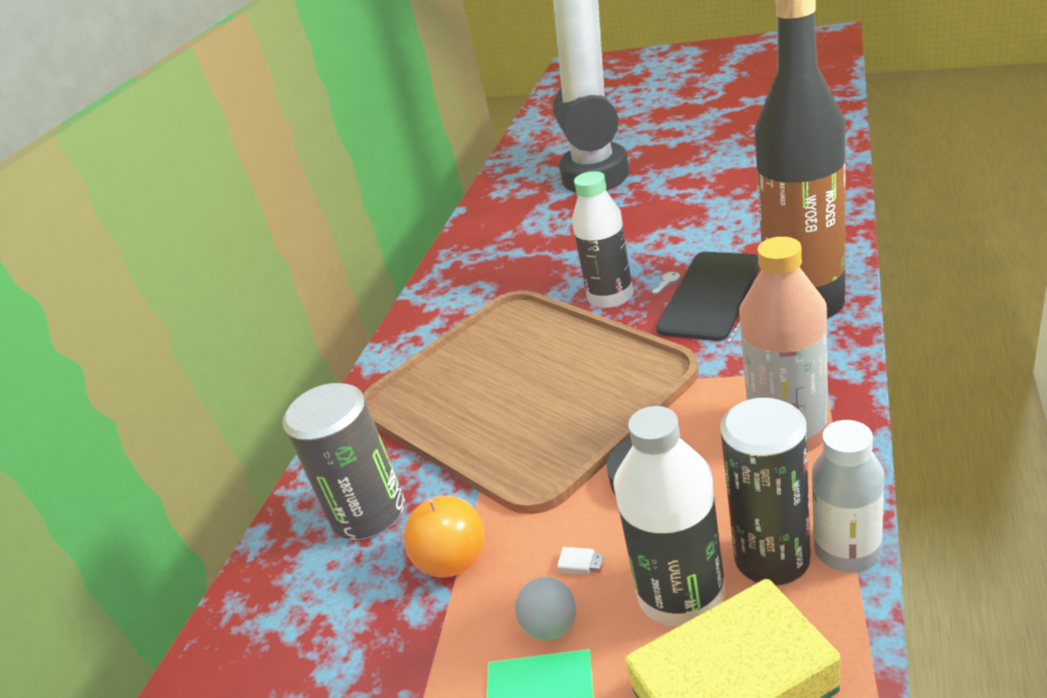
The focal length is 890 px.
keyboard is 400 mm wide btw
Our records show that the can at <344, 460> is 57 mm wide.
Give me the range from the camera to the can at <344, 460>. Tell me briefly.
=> 622 mm.
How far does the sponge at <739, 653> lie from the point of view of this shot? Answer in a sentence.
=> That's 491 mm.
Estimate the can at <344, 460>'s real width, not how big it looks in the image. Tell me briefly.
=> 57 mm
